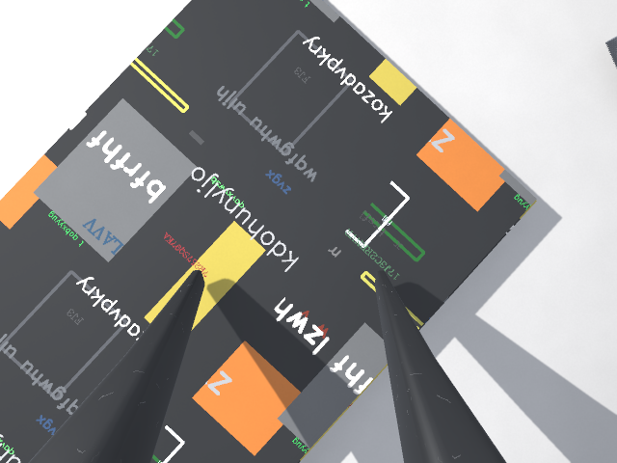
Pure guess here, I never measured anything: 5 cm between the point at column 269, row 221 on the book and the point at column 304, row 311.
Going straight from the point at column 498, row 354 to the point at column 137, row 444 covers 14 cm.
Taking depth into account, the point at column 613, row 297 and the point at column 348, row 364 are 12 cm apart.
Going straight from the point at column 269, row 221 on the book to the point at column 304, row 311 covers 4 cm.
